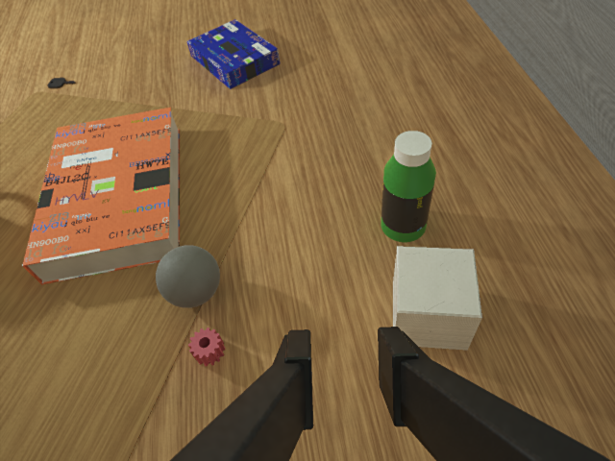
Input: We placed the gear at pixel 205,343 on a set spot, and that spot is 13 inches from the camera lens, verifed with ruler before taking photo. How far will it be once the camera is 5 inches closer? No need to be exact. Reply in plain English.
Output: It works out to 8 inches.
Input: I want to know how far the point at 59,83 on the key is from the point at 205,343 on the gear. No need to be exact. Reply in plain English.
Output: 16 inches
